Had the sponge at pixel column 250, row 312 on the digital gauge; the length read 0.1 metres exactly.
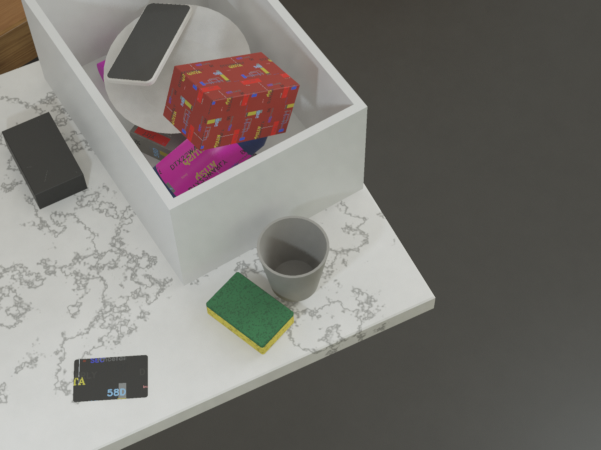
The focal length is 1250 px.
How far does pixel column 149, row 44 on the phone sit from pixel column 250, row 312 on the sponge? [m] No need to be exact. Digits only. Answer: 0.4
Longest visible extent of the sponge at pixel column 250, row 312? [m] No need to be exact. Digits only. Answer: 0.1
